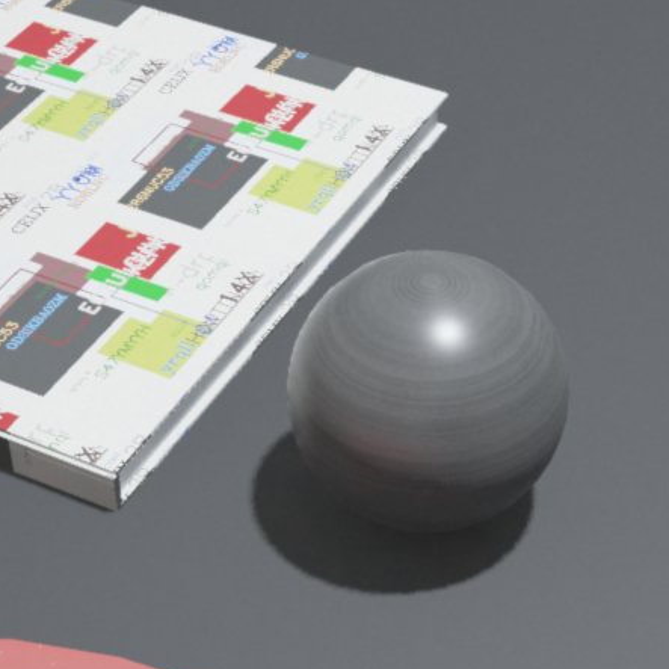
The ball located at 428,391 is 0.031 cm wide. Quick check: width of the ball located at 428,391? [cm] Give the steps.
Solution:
0.031 cm can't be right, so I'll go by the picture.
Depth ≈ 38.4 cm
Edges: (287, 391), (568, 391)
Size in the image = 568 - 287 = 281 px
Focal length ≈ 1960 px
Actual size = depth * size in the image / focal length = 38.4 * 281 / 1960 = 5.5 cm
